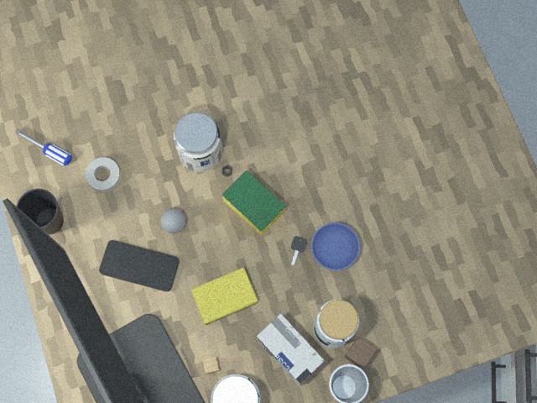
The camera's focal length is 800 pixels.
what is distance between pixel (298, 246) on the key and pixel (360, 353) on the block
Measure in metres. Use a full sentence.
Going straight from pixel (298, 246) on the key to pixel (360, 353) on the block covers 0.23 m.
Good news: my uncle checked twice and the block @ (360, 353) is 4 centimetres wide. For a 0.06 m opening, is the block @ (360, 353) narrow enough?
yes
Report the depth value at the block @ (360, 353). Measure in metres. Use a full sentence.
Seen from the camera, the block @ (360, 353) lies at a depth of 1.44 m.
